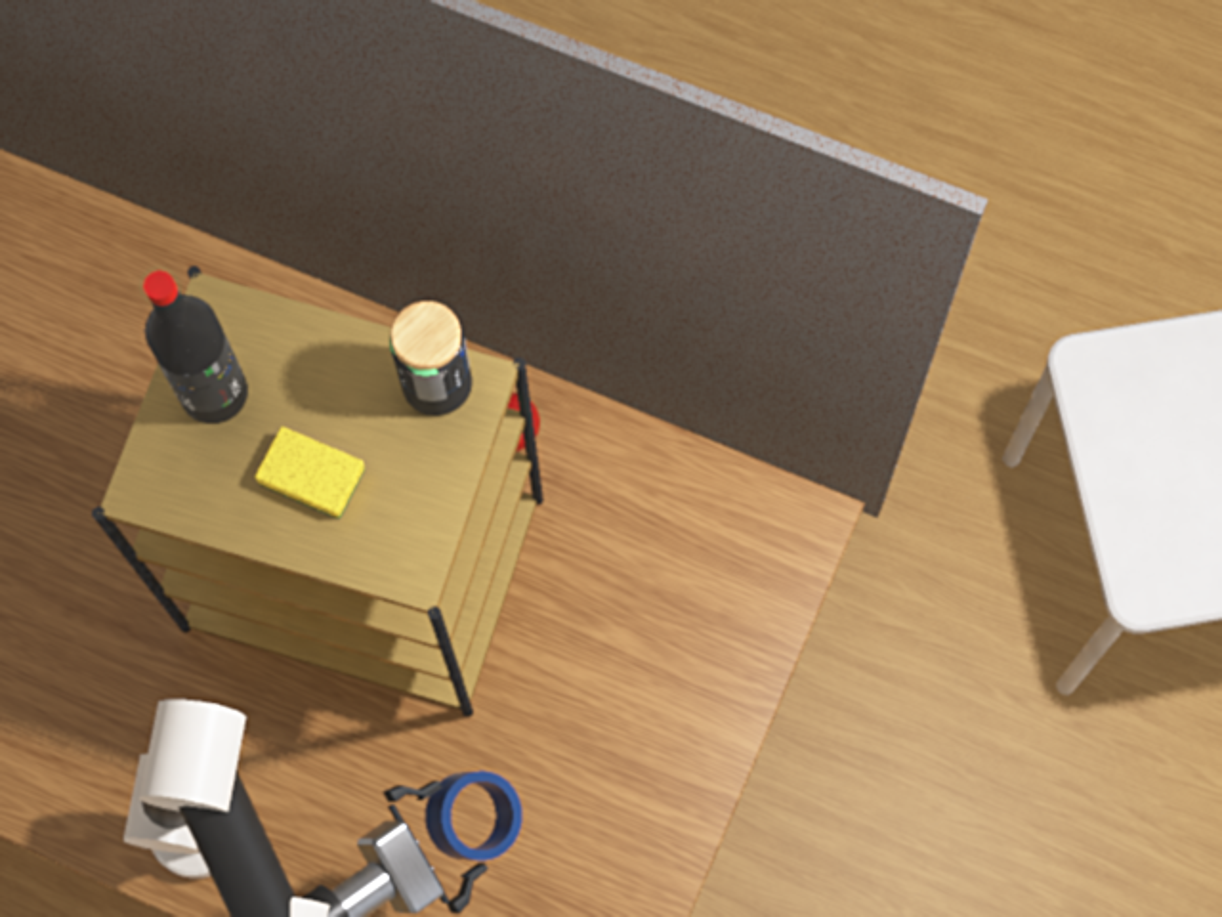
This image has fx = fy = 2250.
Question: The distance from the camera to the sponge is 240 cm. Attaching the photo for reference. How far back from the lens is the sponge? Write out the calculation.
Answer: Distance from the camera ≈ 240.0 cm, as given
So the depth is 240.0 cm.
